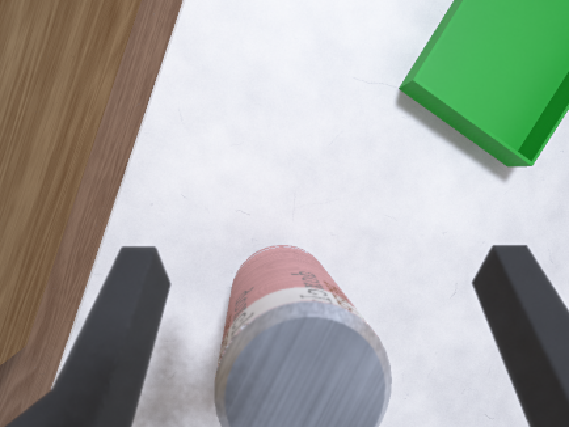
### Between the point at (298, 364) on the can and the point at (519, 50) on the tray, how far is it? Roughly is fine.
25 centimetres

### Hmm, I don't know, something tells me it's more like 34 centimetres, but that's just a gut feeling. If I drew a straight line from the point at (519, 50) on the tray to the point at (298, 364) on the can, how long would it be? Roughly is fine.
25 centimetres

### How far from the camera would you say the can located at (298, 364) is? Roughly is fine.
13 centimetres

